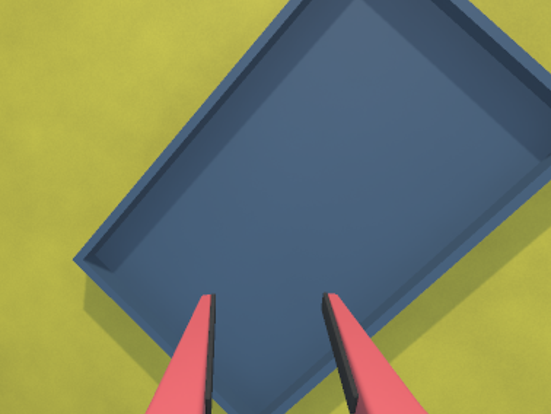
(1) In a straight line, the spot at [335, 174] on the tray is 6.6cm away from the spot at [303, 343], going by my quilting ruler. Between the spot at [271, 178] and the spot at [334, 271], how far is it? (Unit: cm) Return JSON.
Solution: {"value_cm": 4.2}
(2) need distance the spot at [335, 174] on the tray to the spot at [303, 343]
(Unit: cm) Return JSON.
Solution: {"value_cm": 6.6}
